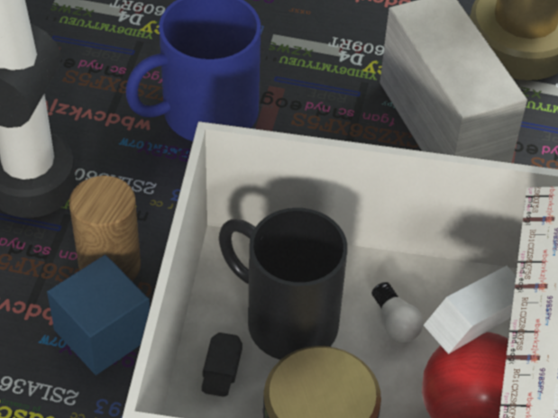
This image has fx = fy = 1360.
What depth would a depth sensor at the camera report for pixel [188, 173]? 995mm
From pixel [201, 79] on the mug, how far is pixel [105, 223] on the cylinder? 169mm
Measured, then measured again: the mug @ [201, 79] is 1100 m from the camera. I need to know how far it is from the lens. I think there's been a mix-up: it looks like 1112mm, not 1100 m.
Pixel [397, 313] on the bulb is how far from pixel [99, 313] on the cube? 224mm
